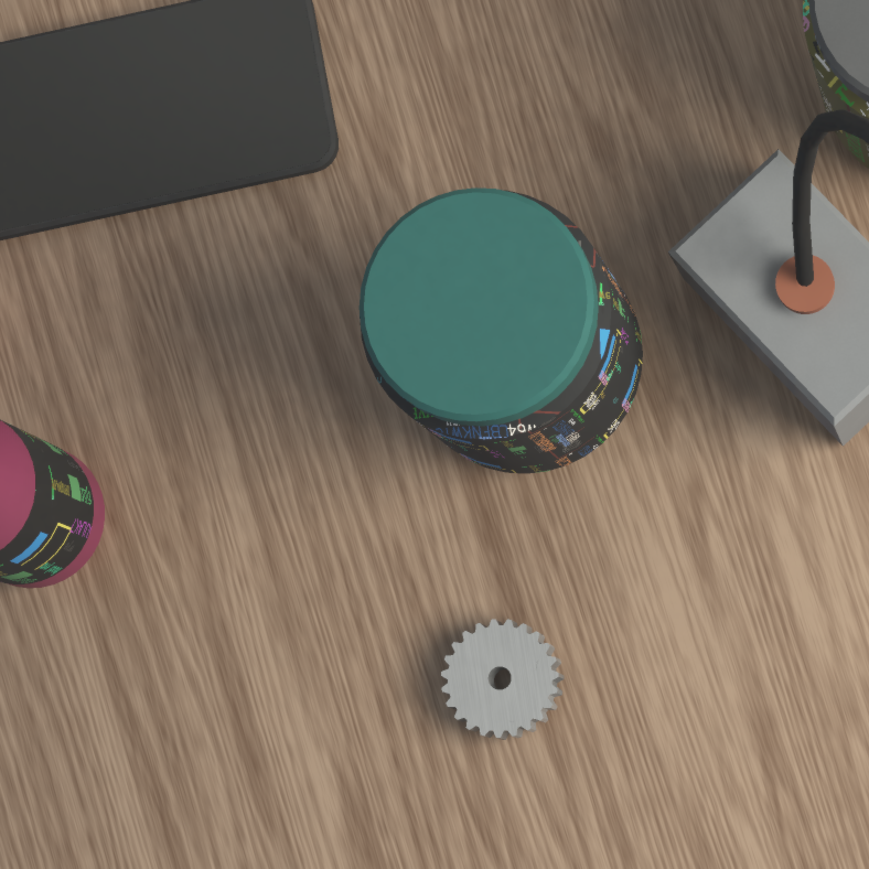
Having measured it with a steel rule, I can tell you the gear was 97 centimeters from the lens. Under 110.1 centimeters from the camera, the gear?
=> yes
